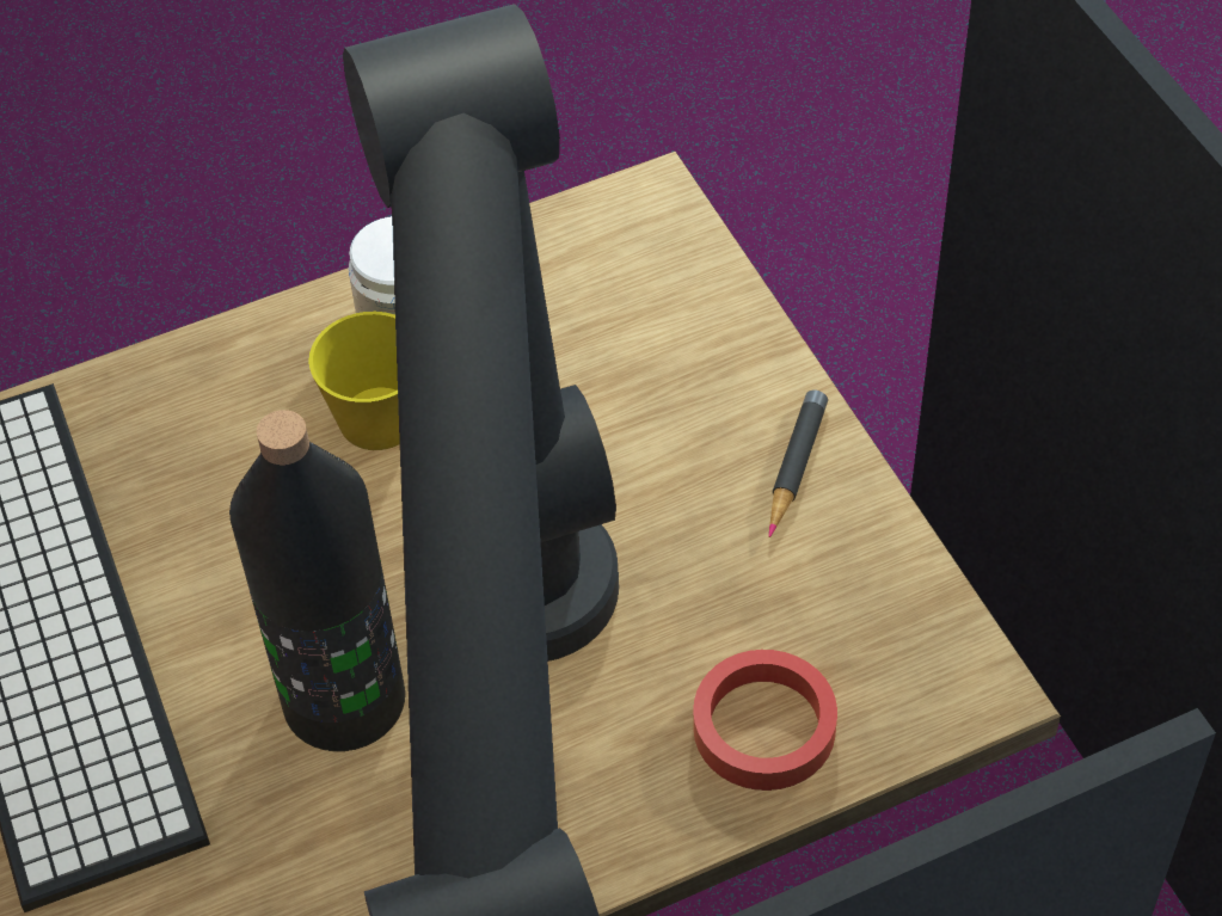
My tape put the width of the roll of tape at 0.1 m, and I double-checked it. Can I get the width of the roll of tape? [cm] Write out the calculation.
Real span ≈ 10.0 cm (as stated)
So the width is 10.0 cm.
